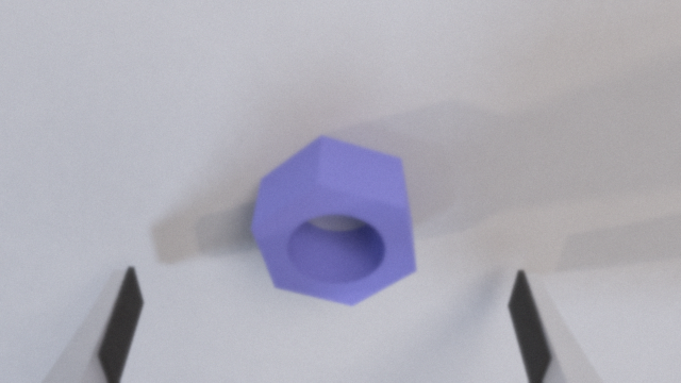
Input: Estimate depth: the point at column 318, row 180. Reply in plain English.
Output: The camera is 9.7 cm from the point at column 318, row 180.
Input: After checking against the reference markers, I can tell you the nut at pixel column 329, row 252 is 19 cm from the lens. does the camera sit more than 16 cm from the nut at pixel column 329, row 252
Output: yes
